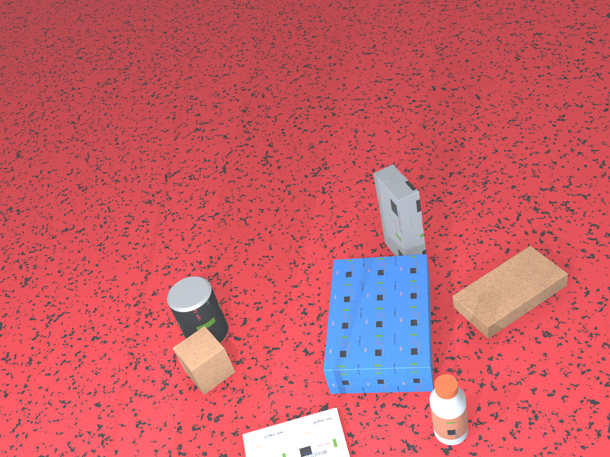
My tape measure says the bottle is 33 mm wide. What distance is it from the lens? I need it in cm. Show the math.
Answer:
Actual size = 3.3 cm (your figure)
Endpoints: (431, 411), (466, 407)
Apparent size = √((466 - 431)² + (411 - 407)²) = 35 px
Focal length ≈ 720 px
Depth = focal length × actual size / apparent size = 720 × 3.3 / 35 = 67.9 cm
